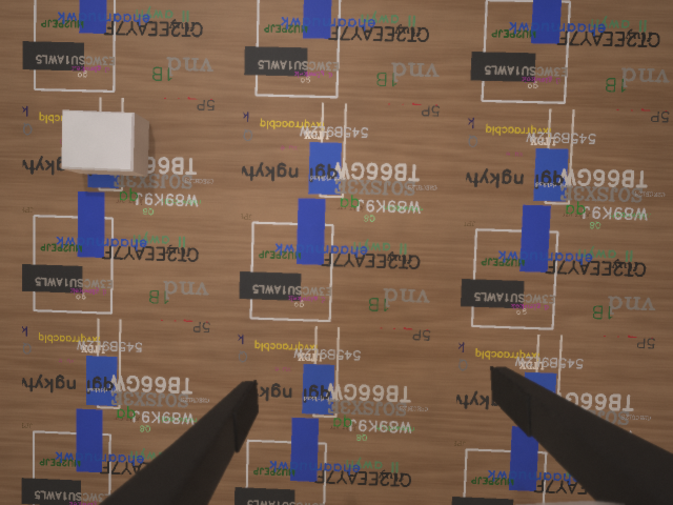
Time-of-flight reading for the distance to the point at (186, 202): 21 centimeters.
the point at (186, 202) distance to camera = 21 centimeters.
